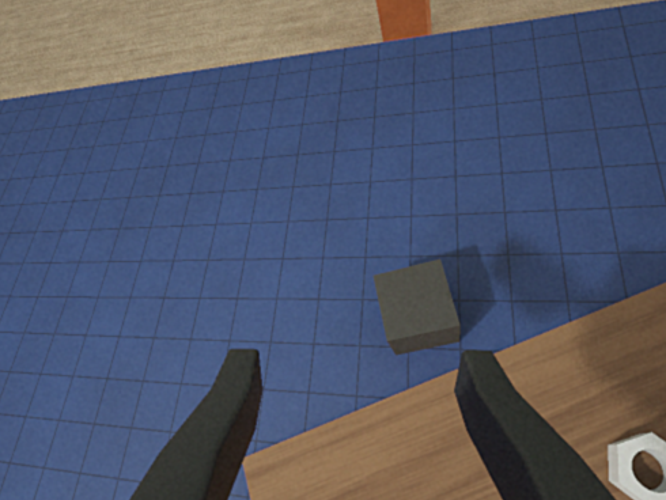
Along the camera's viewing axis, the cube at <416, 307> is 26.7 cm out.
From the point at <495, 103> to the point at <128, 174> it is 35.7 cm.
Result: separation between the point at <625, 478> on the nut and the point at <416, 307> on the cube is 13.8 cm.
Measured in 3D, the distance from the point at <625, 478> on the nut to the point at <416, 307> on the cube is 13.8 cm.
